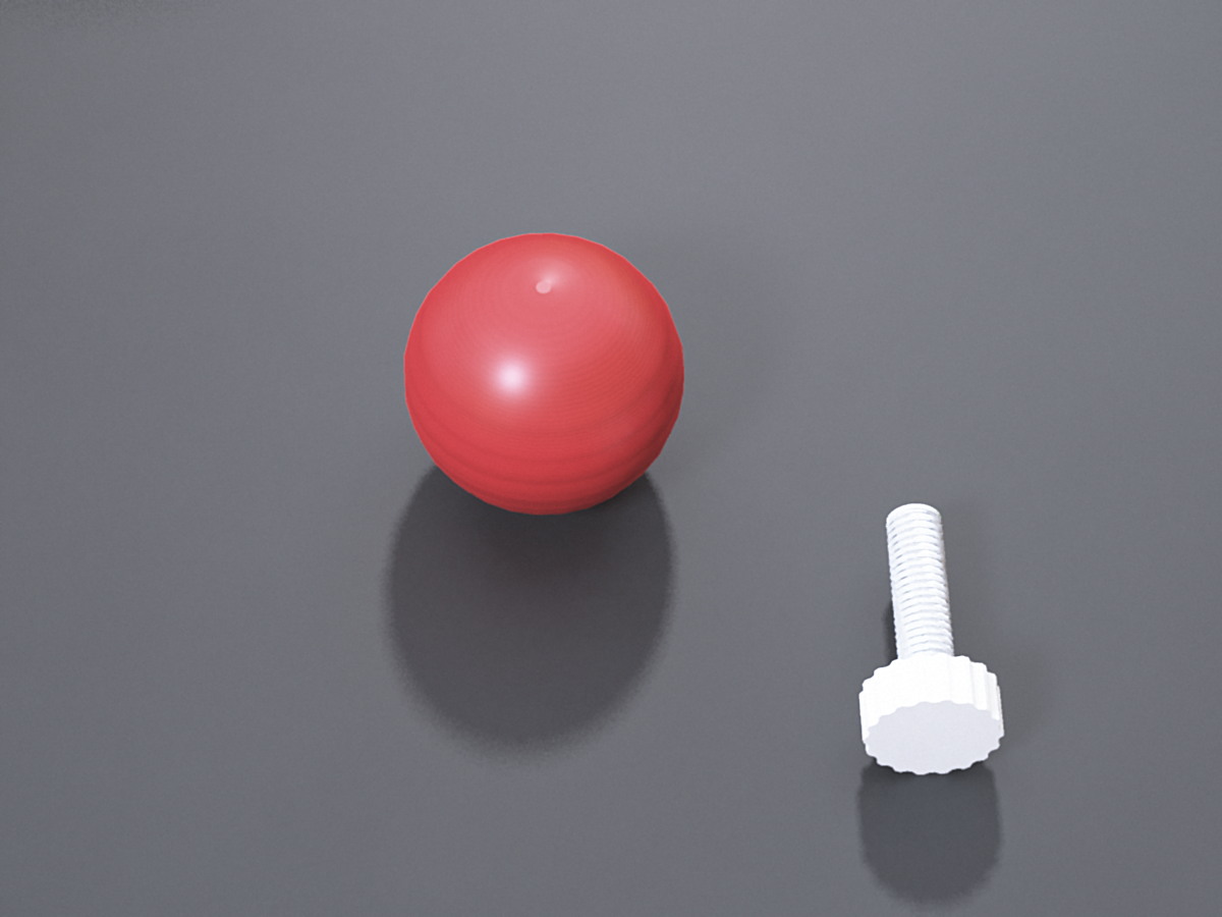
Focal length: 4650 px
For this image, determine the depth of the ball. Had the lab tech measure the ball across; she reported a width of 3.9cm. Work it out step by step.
Actual size = 3.9 cm (given)
Edges: (404, 373), (683, 373)
Size in pixels = 683 - 404 = 279 px
Depth = focal length × actual size / size in pixels = 4650 × 3.9 / 279 = 65.0 cm
